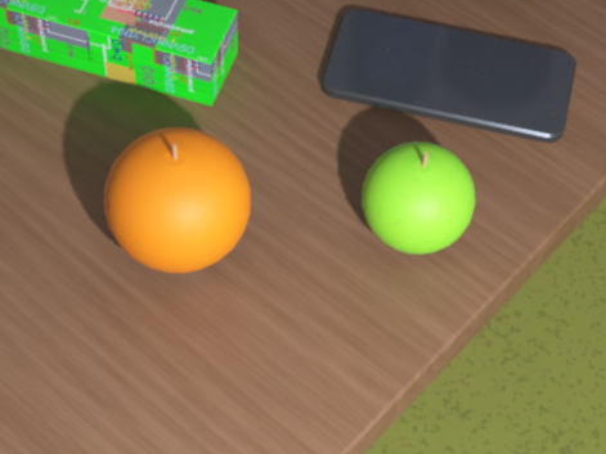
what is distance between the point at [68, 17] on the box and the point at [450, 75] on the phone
9.2 in
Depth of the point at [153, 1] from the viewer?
32.6 in
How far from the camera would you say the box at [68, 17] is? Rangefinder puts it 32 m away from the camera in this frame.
It looks closer to 32.2 in, so I'd double-check that 32 m.
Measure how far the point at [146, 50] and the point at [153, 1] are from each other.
1.4 in
